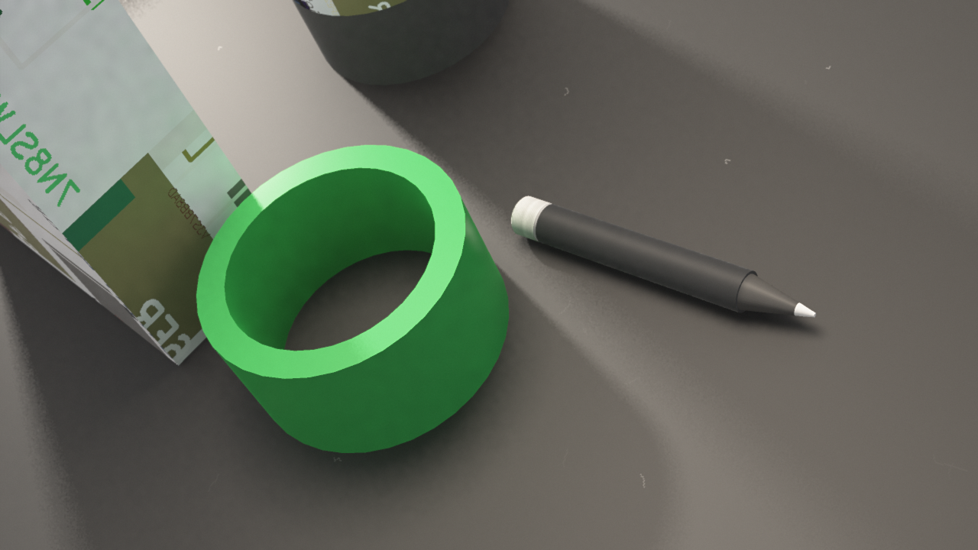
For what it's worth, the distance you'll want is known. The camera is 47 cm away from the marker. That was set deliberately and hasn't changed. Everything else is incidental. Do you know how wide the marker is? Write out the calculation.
Depth ~ 47.0 cm, as given
Opposite edges: (657, 283), (670, 243)
Apparent size = sqrt((670 - 657)**2 + (283 - 243)**2) = 42 px
Focal length ~ 1400 px
Real size = depth * apparent size / focal length = 47.0 * 42 / 1400 = 1.4 cm
